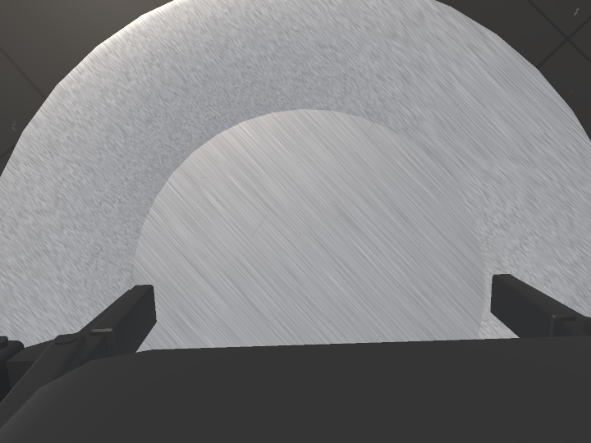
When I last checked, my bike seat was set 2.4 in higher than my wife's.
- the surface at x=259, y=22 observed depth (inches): 6.9
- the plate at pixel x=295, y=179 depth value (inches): 7
